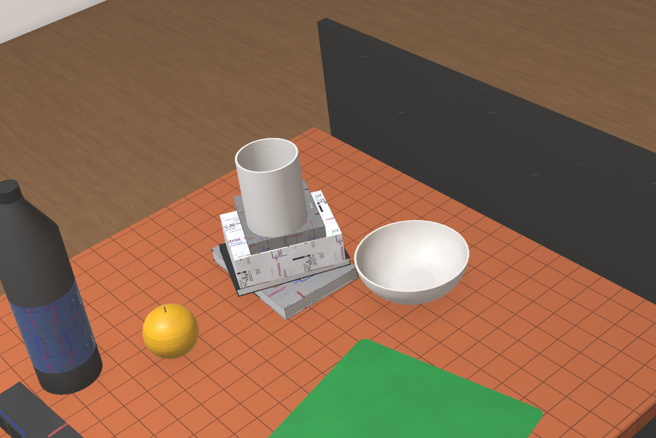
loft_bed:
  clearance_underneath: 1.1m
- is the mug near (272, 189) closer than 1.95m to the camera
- Yes
